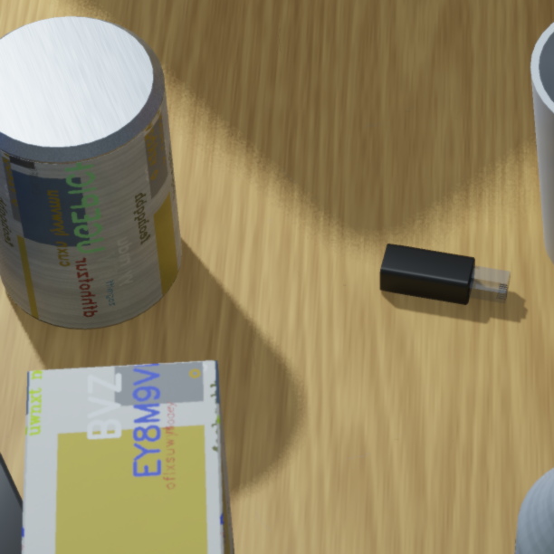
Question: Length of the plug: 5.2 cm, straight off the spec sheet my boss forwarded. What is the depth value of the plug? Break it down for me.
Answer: Real size ≈ 5.2 cm, as given
Edge pixels: (381, 266), (508, 287)
Apparent size = √((508 - 381)² + (287 - 266)²) = 129 px
Focal length ≈ 2340 px
Depth = focal length · real size / apparent size = 2340 · 5.2 / 129 = 94.3 cm
